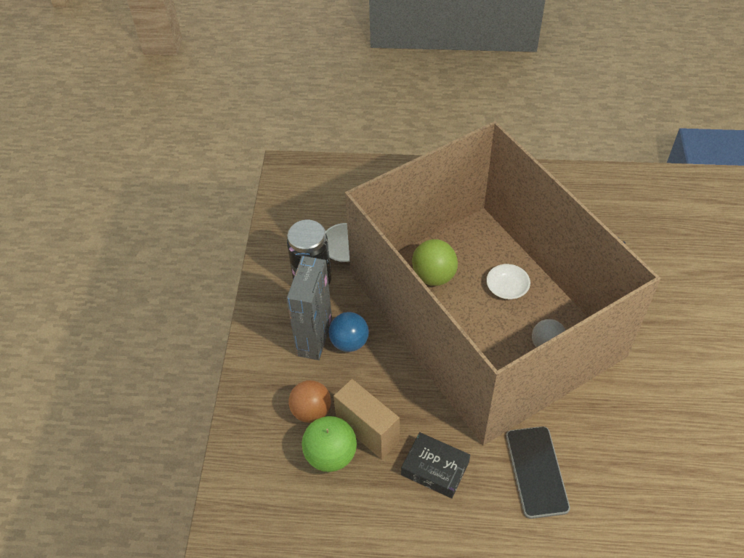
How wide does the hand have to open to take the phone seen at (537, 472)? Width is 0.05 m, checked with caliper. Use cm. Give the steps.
Actual size ≈ 5.0 cm (given)
There's nothing to calculate: the width is 5.0 cm.
